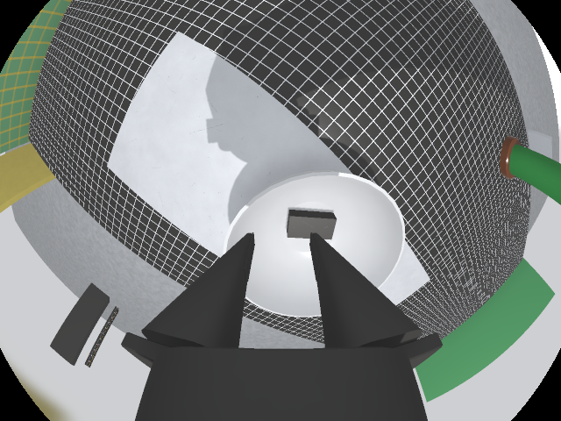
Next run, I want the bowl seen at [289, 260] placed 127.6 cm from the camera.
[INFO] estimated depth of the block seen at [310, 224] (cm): 22.5
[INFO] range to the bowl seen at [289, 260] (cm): 26.5
